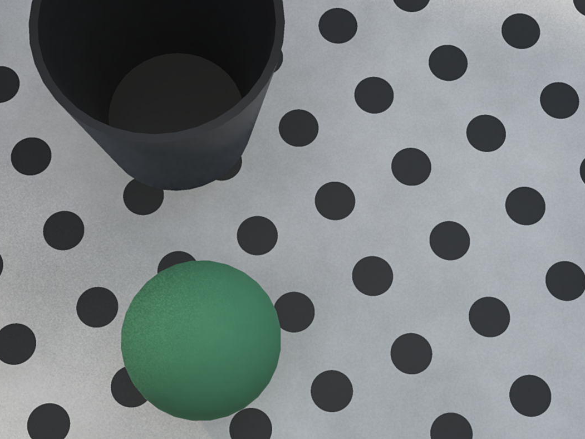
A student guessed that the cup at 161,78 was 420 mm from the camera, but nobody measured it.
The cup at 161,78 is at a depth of 529 mm.
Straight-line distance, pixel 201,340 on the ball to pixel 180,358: 9 mm.
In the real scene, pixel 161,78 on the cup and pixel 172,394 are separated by 138 mm, point to point.
